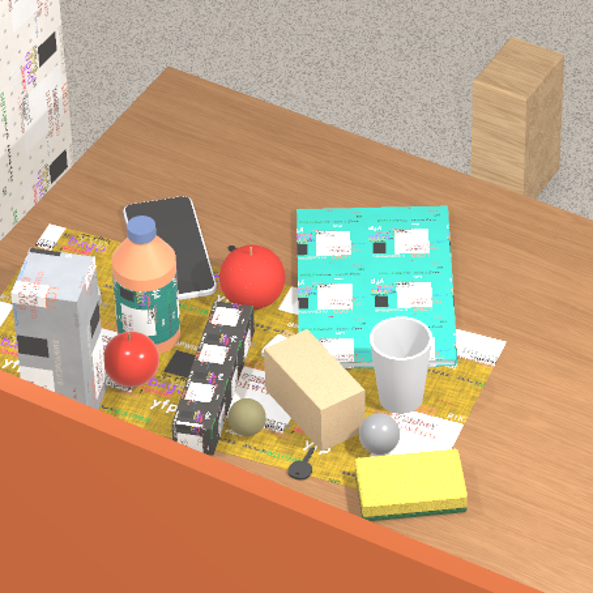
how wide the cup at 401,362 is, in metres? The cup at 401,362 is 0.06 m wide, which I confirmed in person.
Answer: 0.06 m
